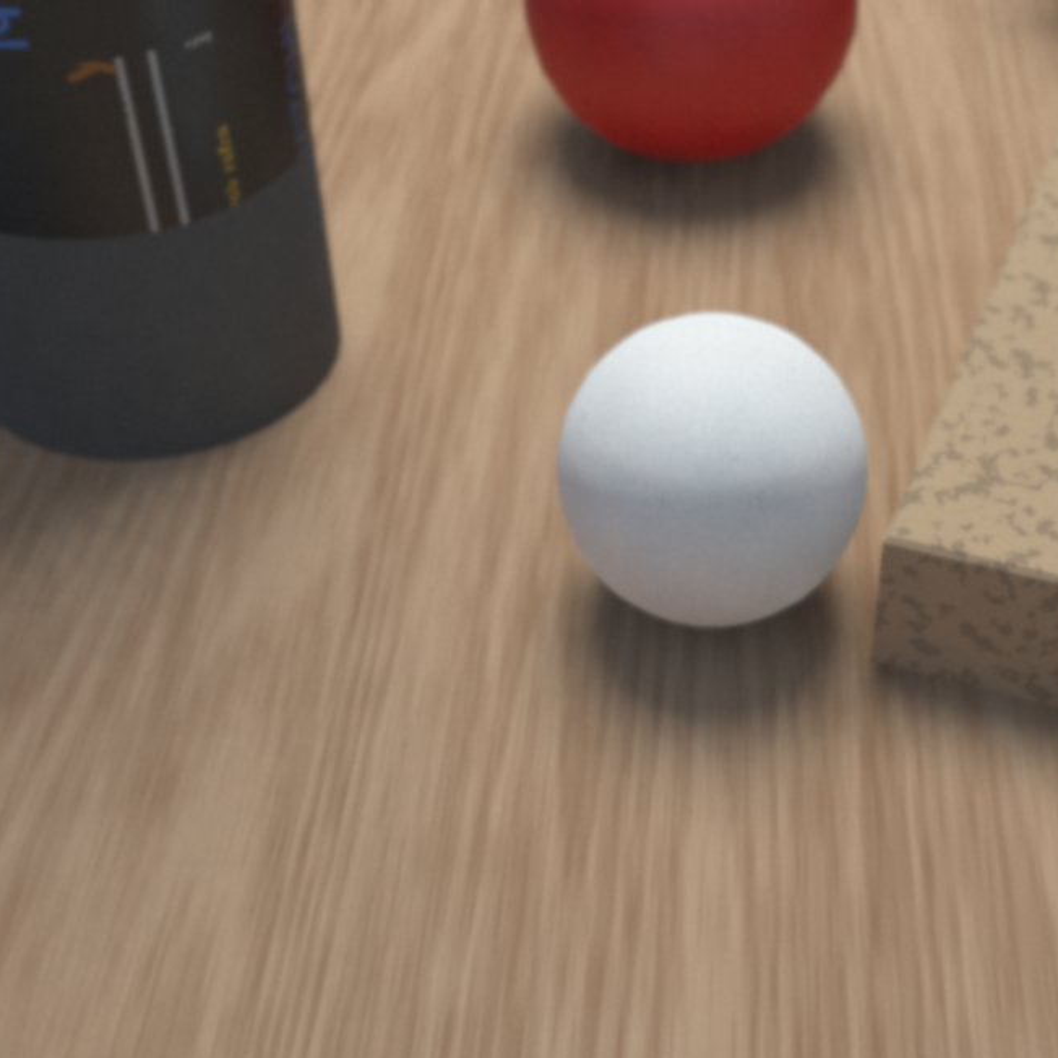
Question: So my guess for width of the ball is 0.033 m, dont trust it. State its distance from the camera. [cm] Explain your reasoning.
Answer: Physical size ≈ 4.1 cm
Edge pixels: (575, 401), (851, 539)
Size in the image = √((851 - 575)² + (539 - 401)²) = 309 px
Focal length ≈ 1900 px
Distance = focal length · physical size / size in the image = 1900 · 4.1 / 309 = 25.2 cm
